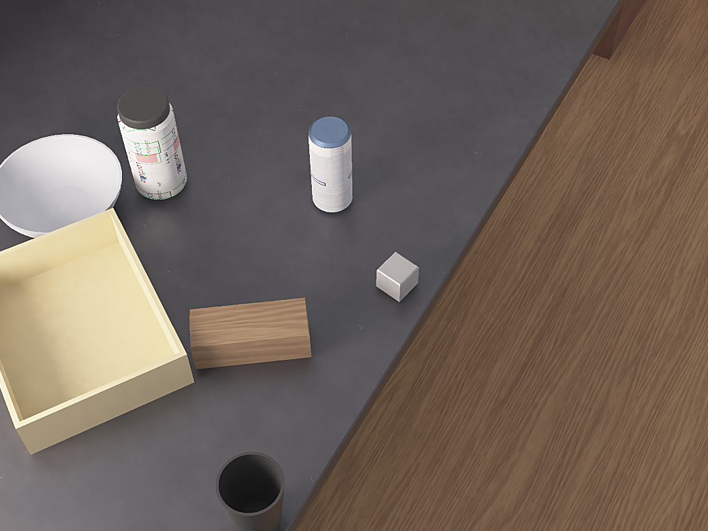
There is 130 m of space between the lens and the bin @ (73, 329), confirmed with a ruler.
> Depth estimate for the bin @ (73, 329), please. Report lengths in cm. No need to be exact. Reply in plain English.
It looks closer to 130 cm, so I'd double-check that 130 m.
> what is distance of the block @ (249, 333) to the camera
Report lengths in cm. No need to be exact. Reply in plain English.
Roughly 124 cm.
